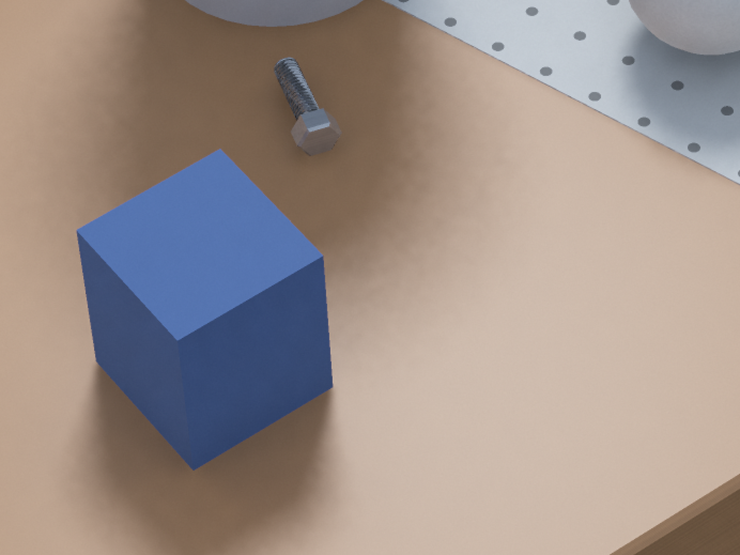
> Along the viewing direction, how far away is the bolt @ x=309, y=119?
Maybe 87.1 cm.
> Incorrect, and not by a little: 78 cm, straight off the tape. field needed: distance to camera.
That's 78 cm.
